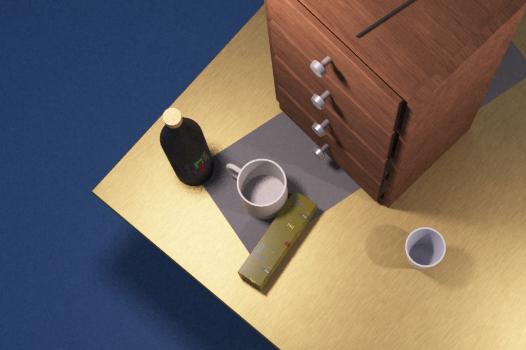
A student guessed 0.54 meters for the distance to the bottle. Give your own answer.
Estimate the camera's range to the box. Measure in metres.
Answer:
It's roughly 1.84 meters from the lens.
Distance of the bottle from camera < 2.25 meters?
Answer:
yes
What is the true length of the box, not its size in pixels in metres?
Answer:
I'd put the box at 0.19 meters.
